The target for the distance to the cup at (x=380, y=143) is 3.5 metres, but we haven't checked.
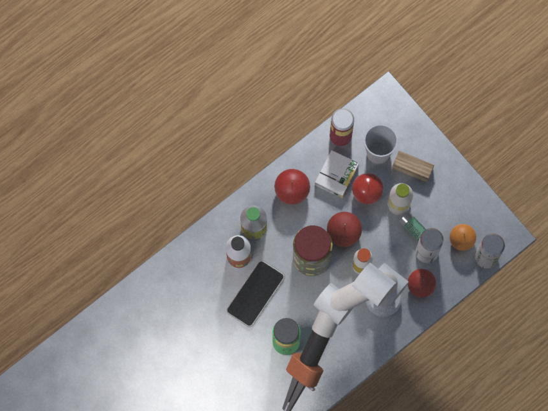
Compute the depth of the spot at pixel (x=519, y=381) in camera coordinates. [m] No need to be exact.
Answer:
4.5 metres
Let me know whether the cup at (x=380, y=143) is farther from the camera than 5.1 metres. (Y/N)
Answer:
N
